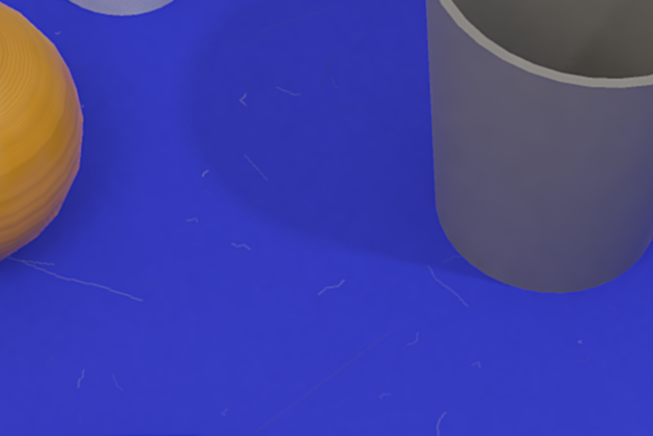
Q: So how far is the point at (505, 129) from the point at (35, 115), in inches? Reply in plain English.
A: It's about 5 inches.
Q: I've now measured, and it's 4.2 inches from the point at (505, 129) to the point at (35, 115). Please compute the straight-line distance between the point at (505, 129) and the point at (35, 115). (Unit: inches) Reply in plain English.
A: I get 4.2 inches.
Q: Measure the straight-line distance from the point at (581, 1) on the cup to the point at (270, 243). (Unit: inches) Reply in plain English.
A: It comes to 3.7 inches.
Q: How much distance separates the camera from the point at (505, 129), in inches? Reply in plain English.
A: The depth is 33.2 inches.
